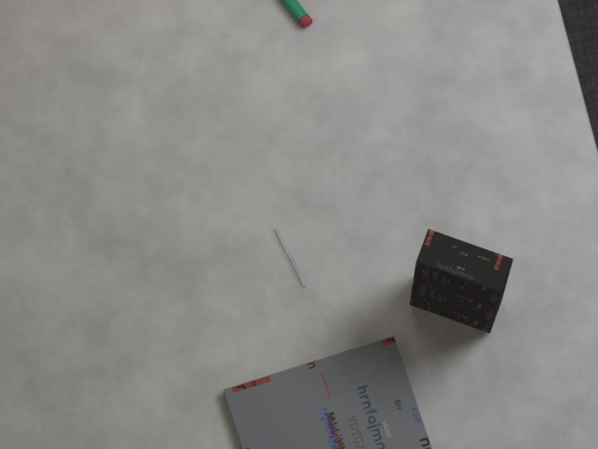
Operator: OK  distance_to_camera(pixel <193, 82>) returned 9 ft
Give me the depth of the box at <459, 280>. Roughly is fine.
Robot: 8 ft.
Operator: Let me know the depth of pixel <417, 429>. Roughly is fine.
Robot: 9 ft.
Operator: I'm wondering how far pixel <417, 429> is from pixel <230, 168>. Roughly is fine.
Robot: 1 ft.
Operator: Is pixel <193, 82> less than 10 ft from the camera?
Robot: Yes.
